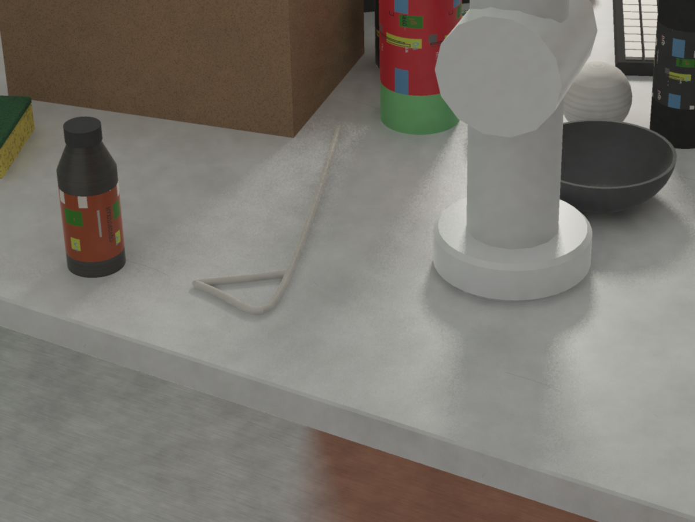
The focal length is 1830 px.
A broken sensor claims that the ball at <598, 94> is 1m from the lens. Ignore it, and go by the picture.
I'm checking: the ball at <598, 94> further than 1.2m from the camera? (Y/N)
Y

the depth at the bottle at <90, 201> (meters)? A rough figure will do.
The distance between the lens and the bottle at <90, 201> is 1.5m.

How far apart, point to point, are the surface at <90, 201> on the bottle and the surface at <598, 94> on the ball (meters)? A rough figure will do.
Taking depth into account, the surface at <90, 201> on the bottle and the surface at <598, 94> on the ball are 0.5m apart.

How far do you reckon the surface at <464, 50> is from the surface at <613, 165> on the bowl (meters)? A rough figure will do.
Measured in 3D, the distance from the surface at <613, 165> on the bowl to the surface at <464, 50> is 0.3m.

